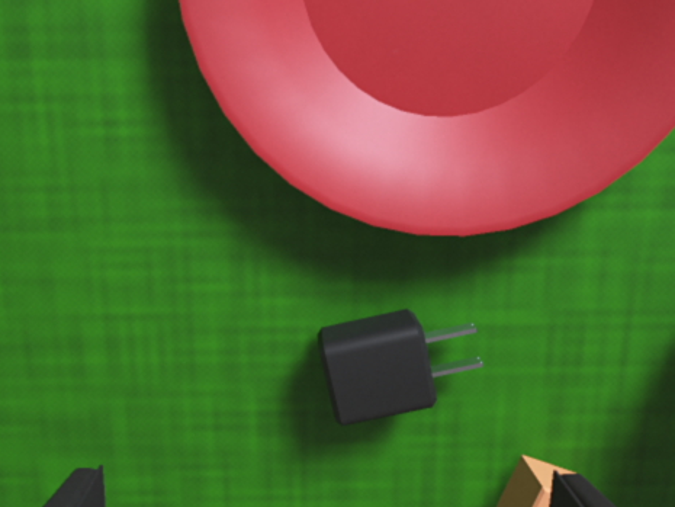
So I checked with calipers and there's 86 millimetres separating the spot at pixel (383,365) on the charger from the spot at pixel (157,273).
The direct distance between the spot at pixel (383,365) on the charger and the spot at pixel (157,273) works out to 86 millimetres.
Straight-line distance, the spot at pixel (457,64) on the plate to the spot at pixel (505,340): 99 millimetres.
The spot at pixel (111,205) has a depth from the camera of 232 millimetres.
